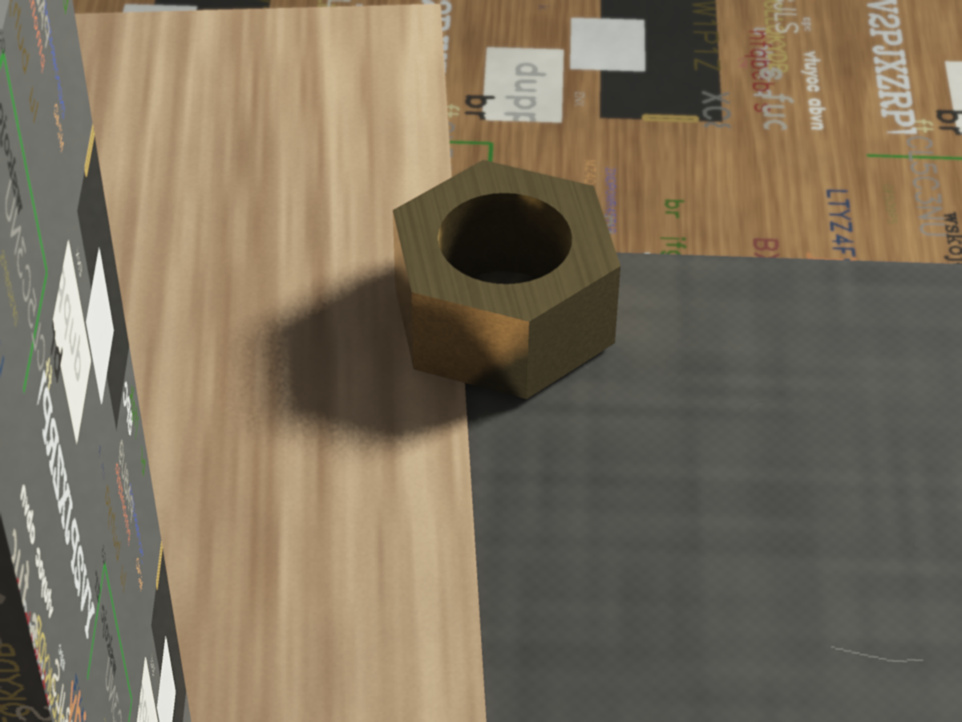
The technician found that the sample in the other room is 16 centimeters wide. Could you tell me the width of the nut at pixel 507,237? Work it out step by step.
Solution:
Distance from the camera ≈ 38.8 cm
Endpoints: (395, 282), (619, 275)
Apparent size = √((619 - 395)² + (282 - 275)²) = 224 px
Focal length ≈ 2110 px
True size = distance from the camera × apparent size / focal length = 38.8 × 224 / 2110 = 4.1 cm
